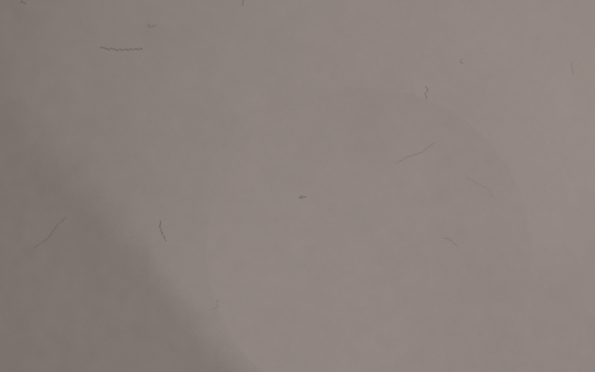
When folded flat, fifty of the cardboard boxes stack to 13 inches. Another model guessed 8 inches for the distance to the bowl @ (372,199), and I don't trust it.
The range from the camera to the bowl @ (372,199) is 15 inches.
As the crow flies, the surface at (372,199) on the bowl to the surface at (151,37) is 2 inches.
